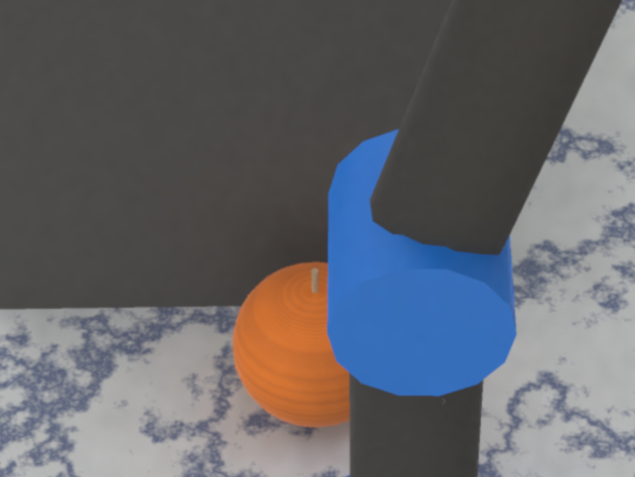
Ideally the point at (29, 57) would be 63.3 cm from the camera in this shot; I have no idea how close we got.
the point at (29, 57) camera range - 81.2 cm
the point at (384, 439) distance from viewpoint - 71.5 cm
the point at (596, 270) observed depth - 91.2 cm
